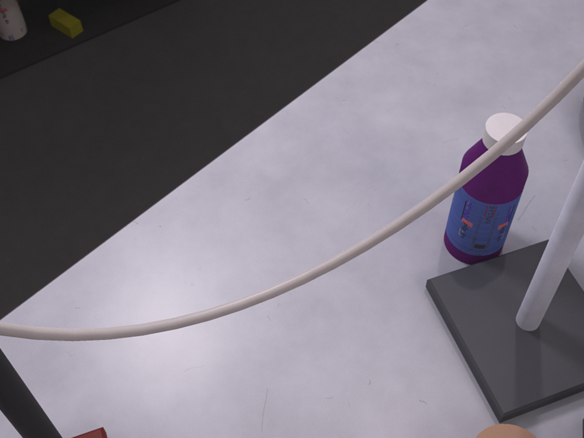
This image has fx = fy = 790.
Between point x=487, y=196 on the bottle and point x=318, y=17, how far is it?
About 162.7 cm.
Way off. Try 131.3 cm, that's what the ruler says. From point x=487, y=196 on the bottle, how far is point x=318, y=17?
Using the given value, 131.3 cm.
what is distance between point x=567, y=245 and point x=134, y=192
Straight line: 111.2 cm.
